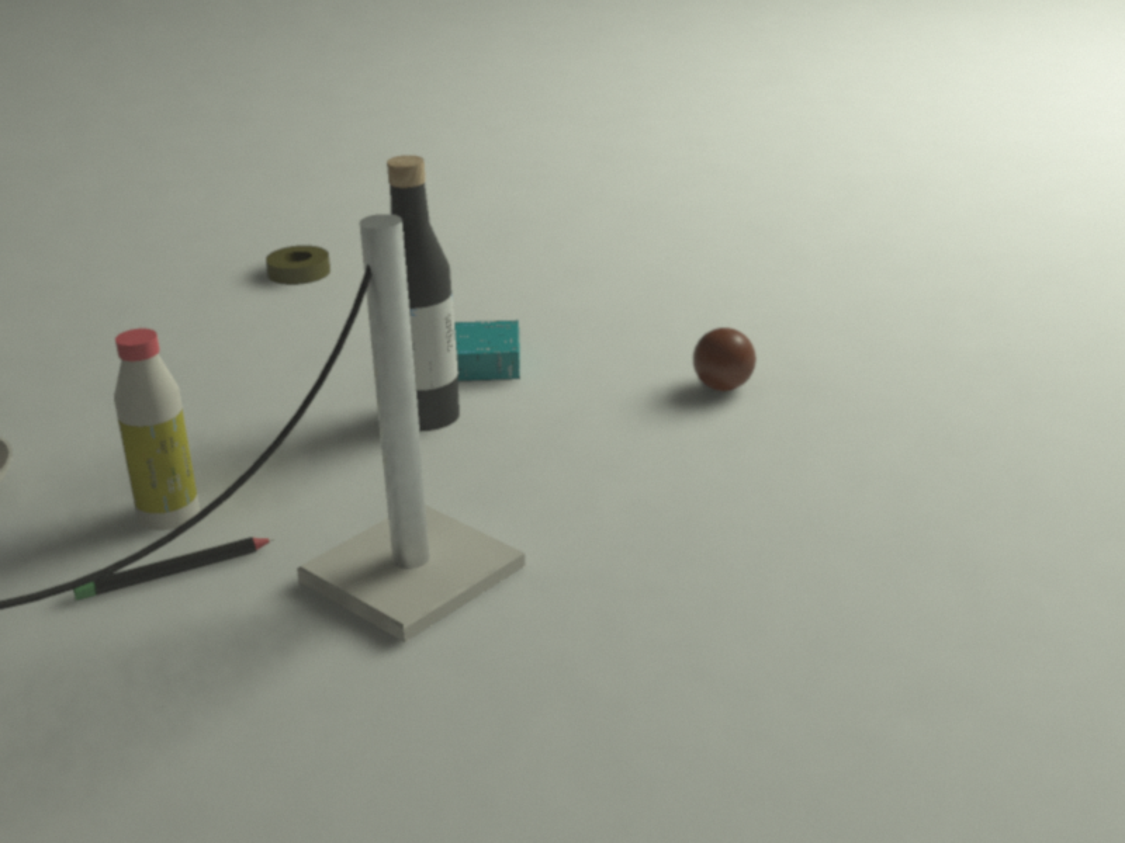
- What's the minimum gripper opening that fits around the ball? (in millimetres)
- Around 55 mm, I'd say.
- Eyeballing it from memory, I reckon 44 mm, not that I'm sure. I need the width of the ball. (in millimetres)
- Close to 55 mm.
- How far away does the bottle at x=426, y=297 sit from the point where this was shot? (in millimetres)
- The bottle at x=426, y=297 sits about 1170 mm away.
